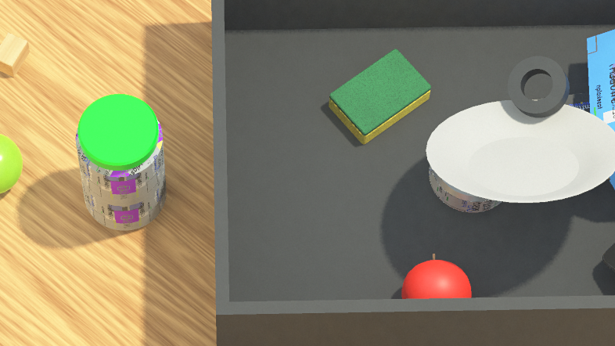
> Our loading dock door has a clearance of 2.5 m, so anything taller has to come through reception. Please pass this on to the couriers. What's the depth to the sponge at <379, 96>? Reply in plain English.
Along the camera's viewing axis, the sponge at <379, 96> is 2.08 m out.
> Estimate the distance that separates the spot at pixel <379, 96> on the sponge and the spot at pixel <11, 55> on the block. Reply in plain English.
The direct distance between the spot at pixel <379, 96> on the sponge and the spot at pixel <11, 55> on the block works out to 0.38 m.
